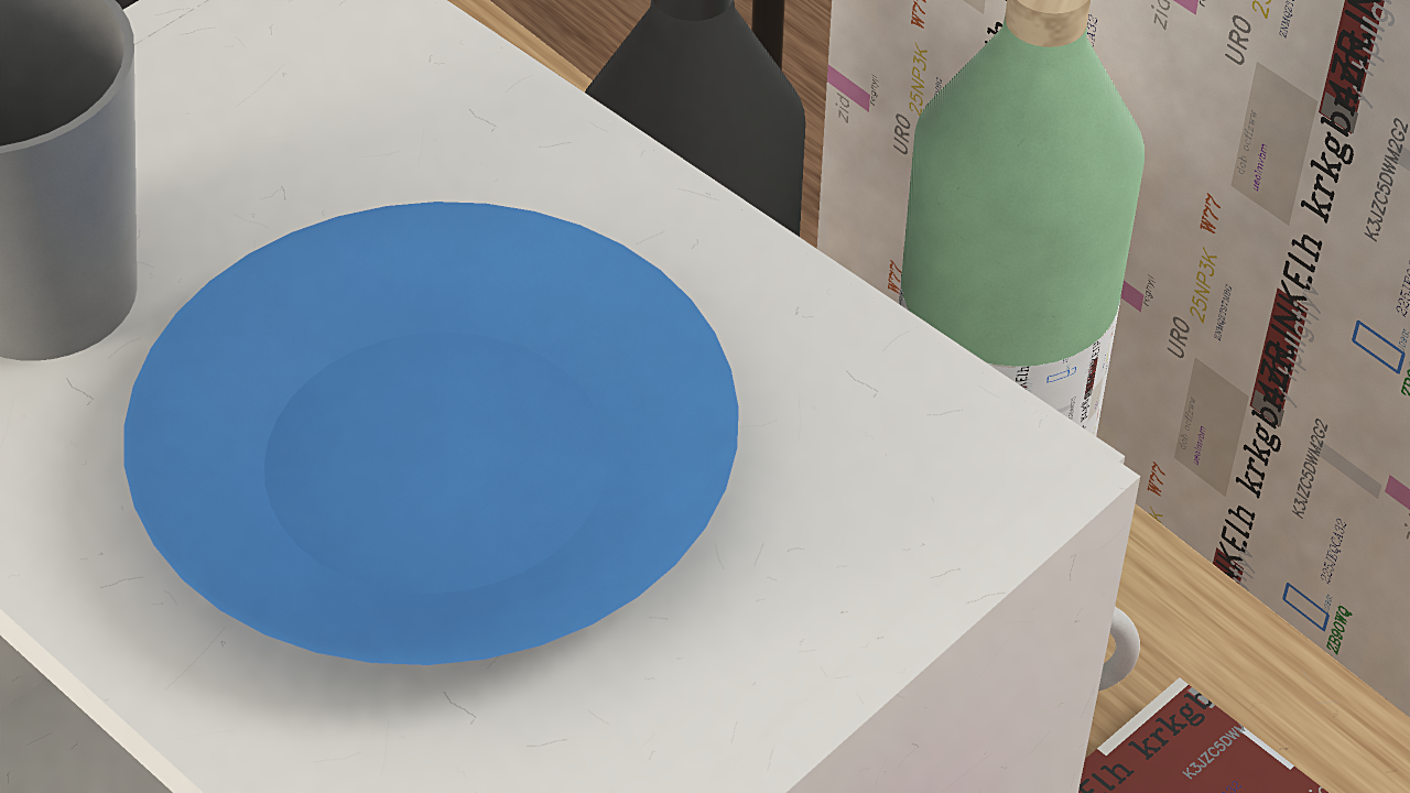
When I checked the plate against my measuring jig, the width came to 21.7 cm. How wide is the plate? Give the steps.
Real size ≈ 21.7 cm (from the question)
No estimate is needed, so the answer is 21.7 cm.
